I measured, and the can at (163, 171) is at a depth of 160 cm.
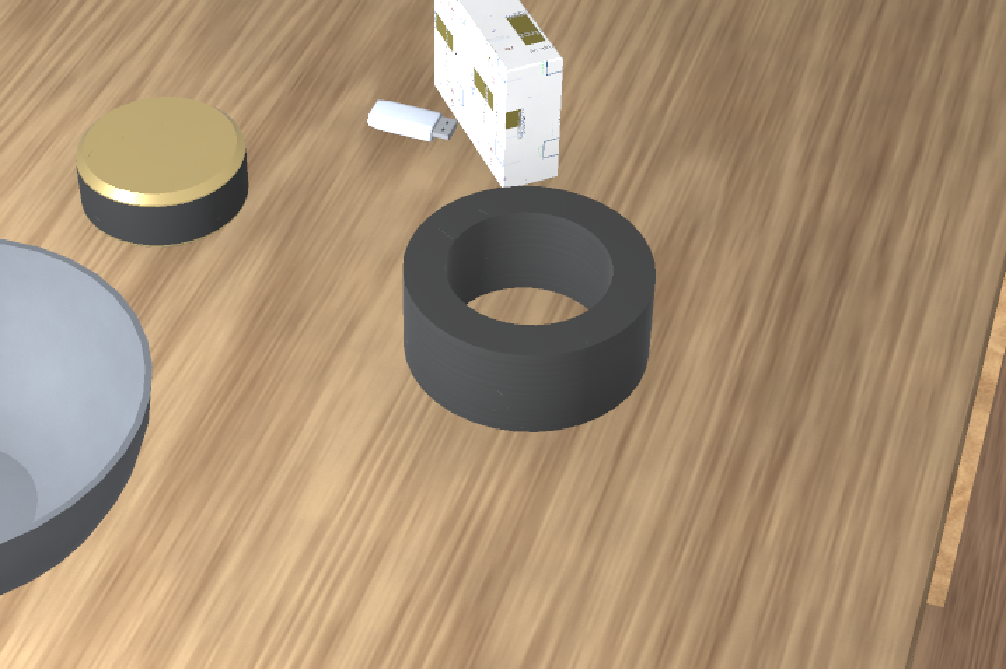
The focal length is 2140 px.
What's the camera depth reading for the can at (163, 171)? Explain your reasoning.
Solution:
Depth = 160.0 cm (as stated)
So the depth is 160.0 cm.
